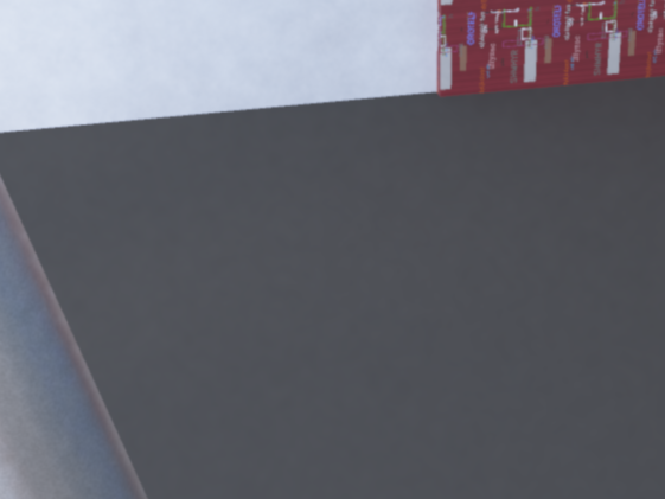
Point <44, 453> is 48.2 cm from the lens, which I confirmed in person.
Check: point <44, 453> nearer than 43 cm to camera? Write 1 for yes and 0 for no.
0

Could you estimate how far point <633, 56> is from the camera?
145.9 cm.

